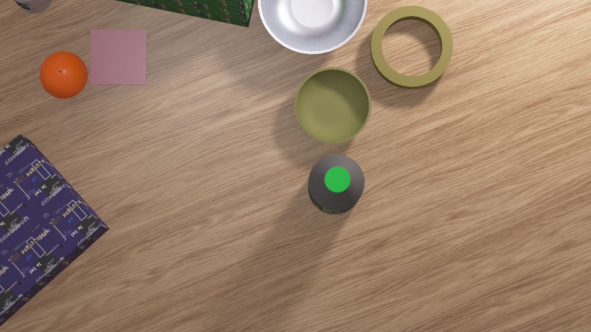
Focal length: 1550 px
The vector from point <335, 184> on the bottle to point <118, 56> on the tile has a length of 0.35 metres.
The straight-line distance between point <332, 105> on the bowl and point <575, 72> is 0.31 metres.
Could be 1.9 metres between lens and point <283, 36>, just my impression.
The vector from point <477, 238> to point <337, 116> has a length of 0.23 metres.
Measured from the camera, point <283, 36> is 1.94 metres away.
